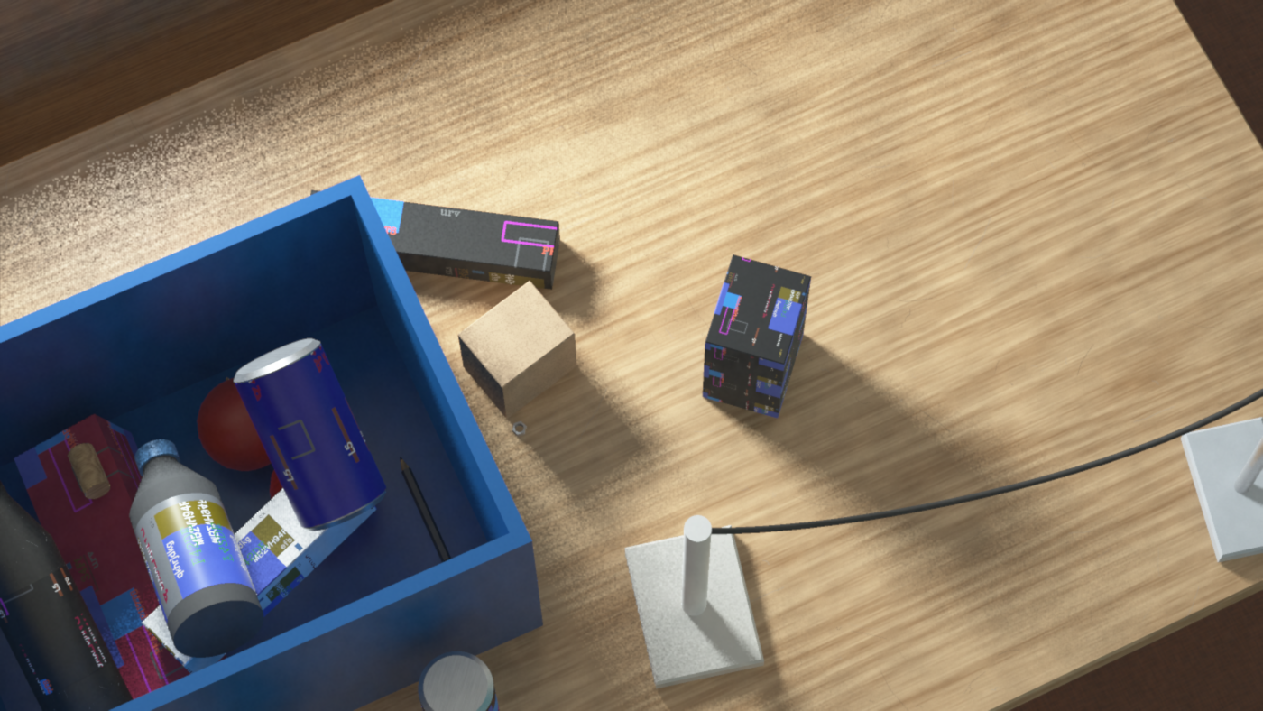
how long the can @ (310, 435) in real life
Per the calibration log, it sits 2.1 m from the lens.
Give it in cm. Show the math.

Depth = 210.0 cm (given)
Opposite edges: (272, 351), (348, 519)
Apparent span = sqrt((348 - 272)**2 + (519 - 351)**2) = 184 px
Focal length ~ 2970 px
Actual span = depth * apparent span / focal length = 210.0 * 184 / 2970 = 13.0 cm
